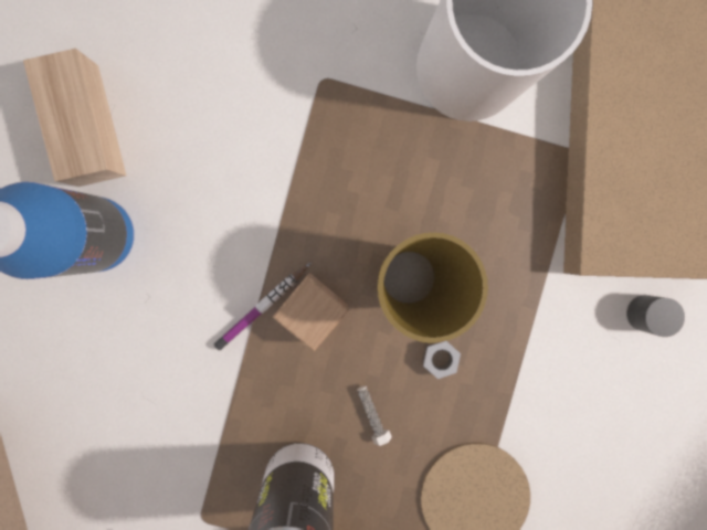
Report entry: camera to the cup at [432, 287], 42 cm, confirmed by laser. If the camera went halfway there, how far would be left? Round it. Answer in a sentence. That comes to 21 cm.
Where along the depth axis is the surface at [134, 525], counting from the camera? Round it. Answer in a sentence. The depth is 42 cm.
